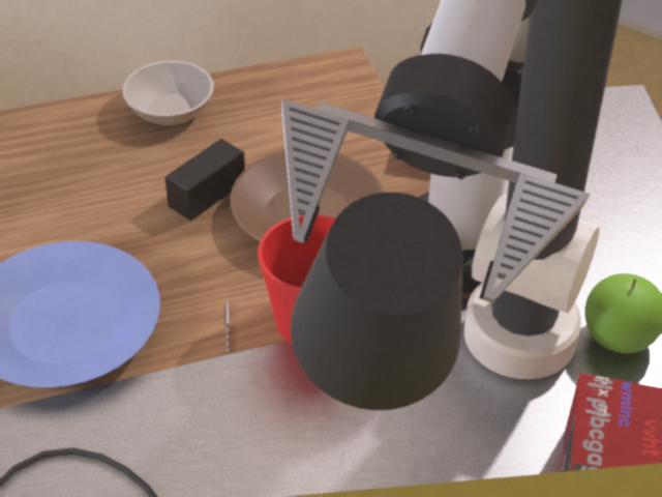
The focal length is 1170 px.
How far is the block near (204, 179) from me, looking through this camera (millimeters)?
1076 millimetres
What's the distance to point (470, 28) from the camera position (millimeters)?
603 millimetres
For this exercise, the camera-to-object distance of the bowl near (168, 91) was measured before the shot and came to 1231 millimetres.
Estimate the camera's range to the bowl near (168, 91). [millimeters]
1231 millimetres
